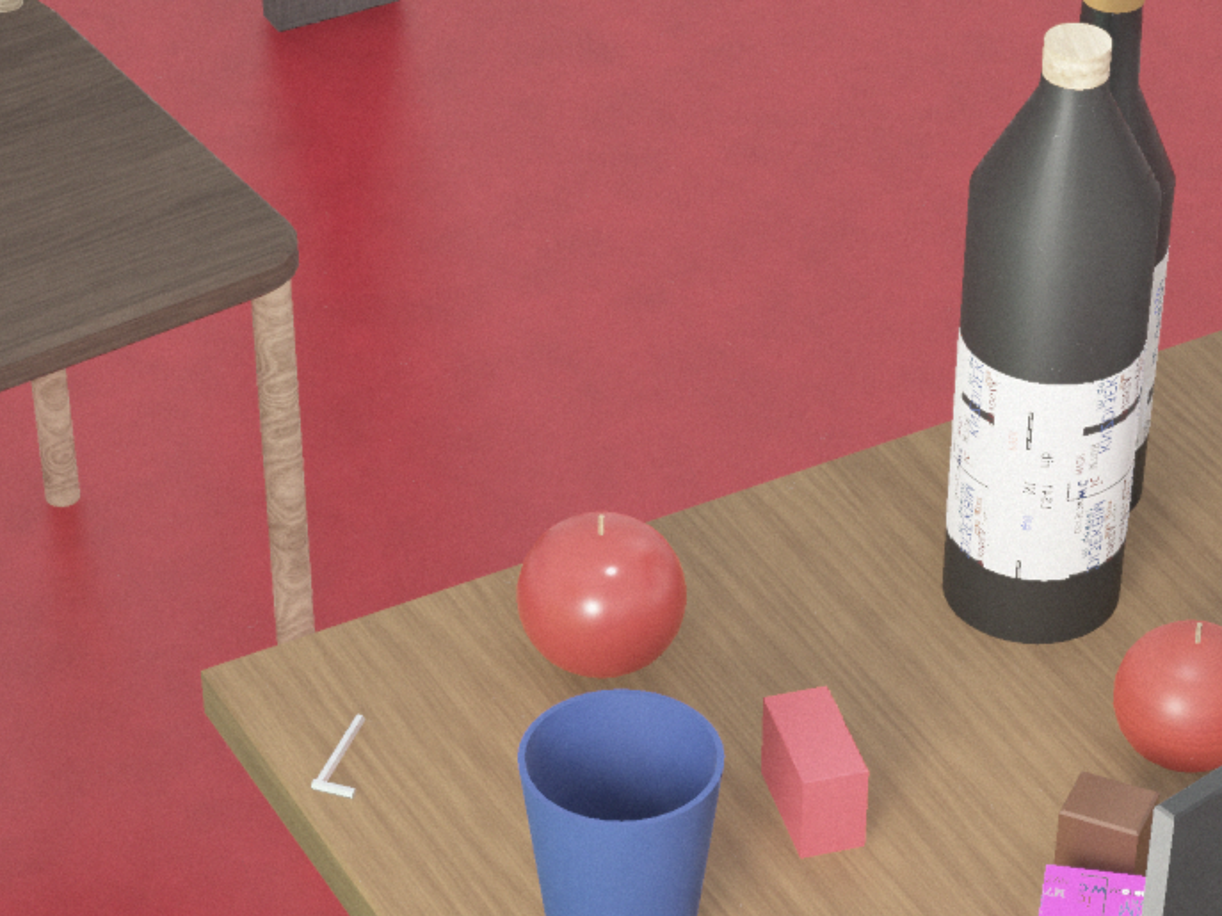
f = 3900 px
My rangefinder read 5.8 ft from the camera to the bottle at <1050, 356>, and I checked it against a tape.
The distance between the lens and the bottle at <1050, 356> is 5.8 ft.
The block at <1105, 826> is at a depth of 5.6 ft.
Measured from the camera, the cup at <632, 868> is 5.3 ft away.
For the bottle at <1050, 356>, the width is 0.3 ft.
